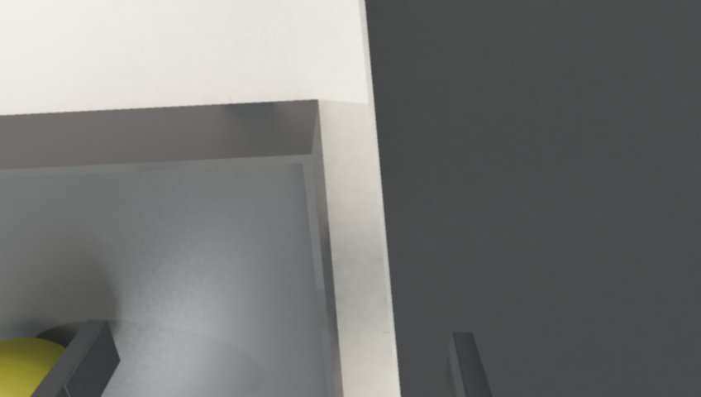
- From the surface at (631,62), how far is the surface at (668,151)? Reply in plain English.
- About 24.6cm apart.
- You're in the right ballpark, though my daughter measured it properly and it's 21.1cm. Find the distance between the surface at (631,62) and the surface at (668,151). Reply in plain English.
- Straight line: 21.1cm.
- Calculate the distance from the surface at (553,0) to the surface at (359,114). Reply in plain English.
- It comes to 75.8cm.
